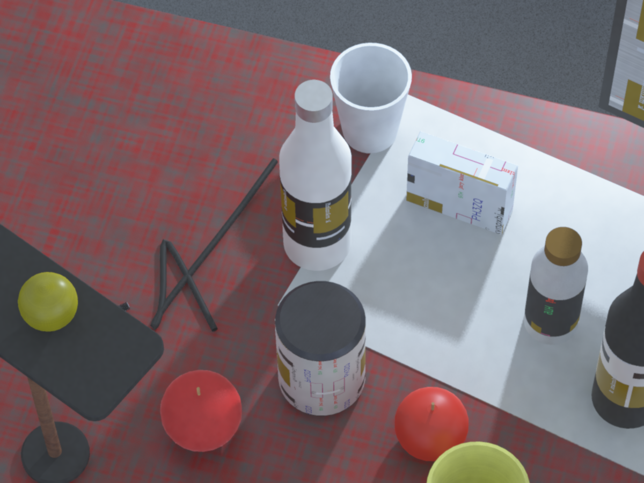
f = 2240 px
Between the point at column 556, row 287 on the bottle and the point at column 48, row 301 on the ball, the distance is 46 centimeters.
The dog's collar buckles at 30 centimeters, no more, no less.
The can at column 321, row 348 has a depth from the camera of 181 centimeters.
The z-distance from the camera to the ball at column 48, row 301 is 160 centimeters.
